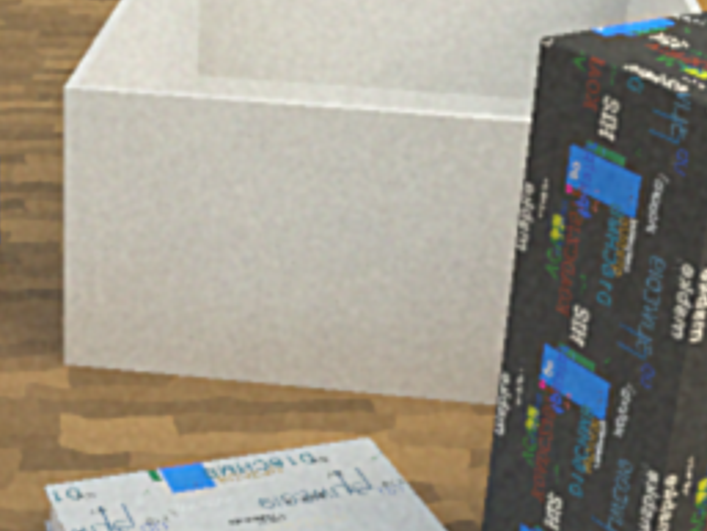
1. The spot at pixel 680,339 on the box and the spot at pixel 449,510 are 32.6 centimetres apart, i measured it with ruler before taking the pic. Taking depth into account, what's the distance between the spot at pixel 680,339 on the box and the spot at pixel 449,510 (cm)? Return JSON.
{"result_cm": 32.6}
